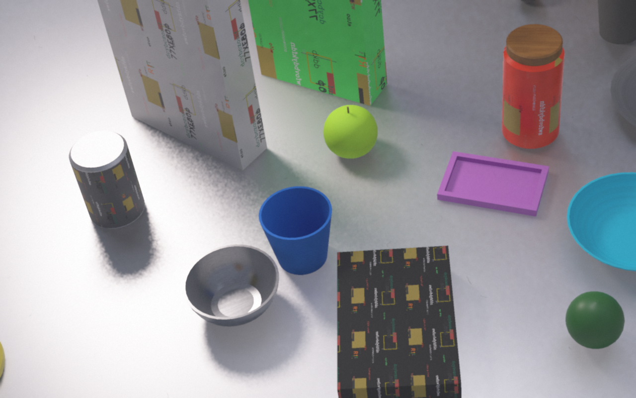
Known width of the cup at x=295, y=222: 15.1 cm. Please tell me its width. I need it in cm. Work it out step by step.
Real span = 15.1 cm (given)
No estimate is needed, so the answer is 15.1 cm.
